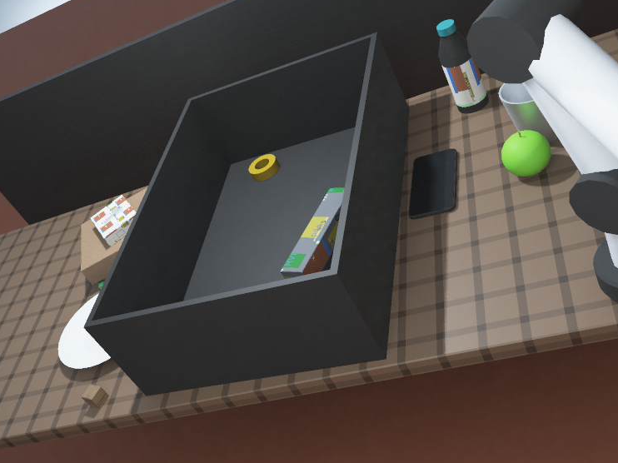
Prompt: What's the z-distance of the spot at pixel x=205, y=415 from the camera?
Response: Approximately 1959 mm.

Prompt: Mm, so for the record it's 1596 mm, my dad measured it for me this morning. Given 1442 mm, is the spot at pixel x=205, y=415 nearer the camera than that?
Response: no

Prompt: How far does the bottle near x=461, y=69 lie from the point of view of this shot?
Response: 1068 mm from the camera.

